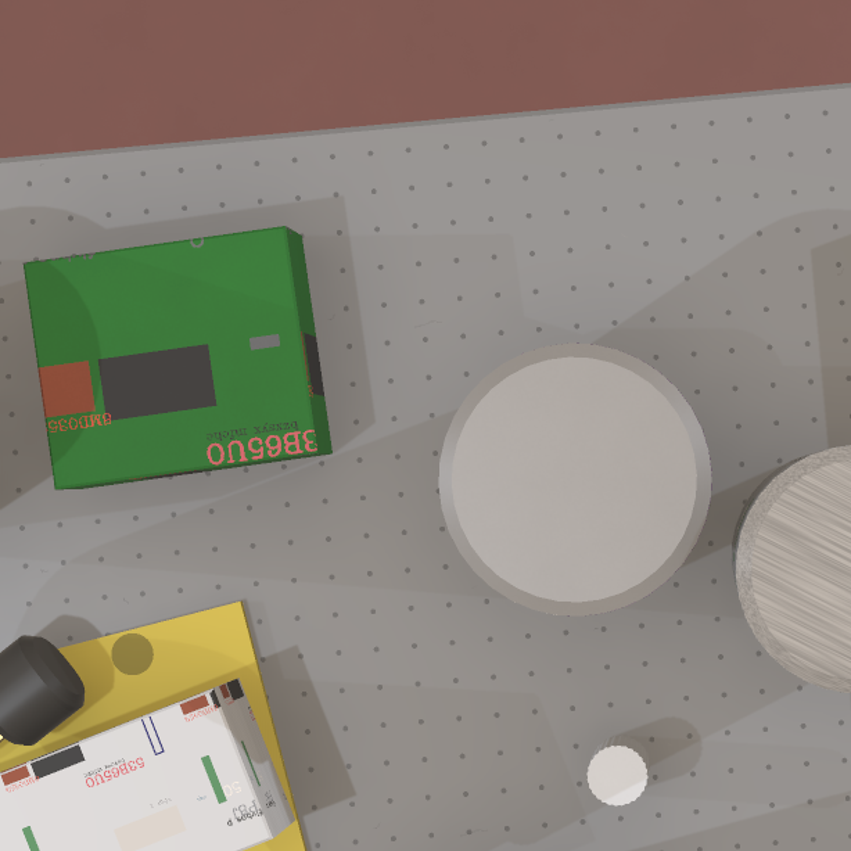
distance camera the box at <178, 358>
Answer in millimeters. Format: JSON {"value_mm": 653}
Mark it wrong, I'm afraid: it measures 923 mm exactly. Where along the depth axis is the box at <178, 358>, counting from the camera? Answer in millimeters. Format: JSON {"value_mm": 923}
